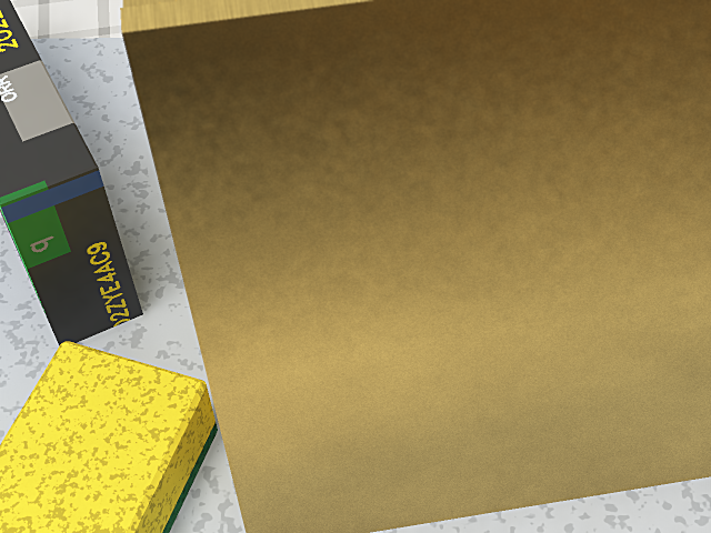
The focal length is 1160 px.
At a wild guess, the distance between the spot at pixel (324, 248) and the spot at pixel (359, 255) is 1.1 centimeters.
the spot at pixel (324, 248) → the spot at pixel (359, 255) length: 1 centimeter.
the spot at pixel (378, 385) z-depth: 34.4 centimeters.
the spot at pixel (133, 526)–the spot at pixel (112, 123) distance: 23.1 centimeters.
